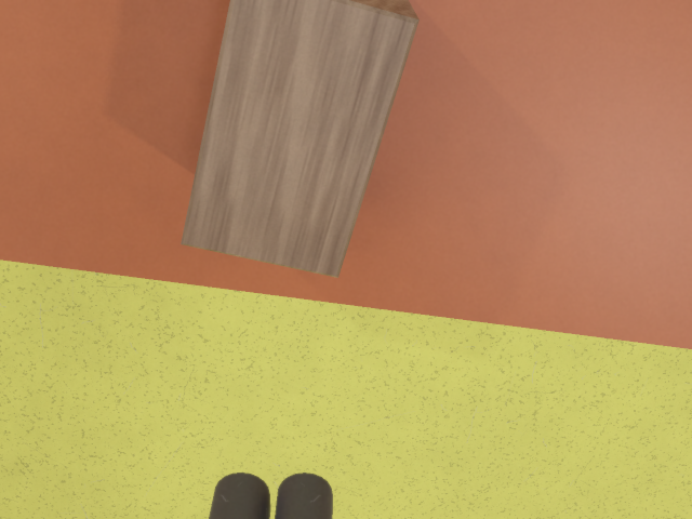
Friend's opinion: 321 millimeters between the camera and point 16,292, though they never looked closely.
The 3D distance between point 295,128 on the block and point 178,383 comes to 159 millimeters.
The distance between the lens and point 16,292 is 332 millimeters.
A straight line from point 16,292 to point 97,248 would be 41 millimeters long.
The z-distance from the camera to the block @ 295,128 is 245 millimeters.
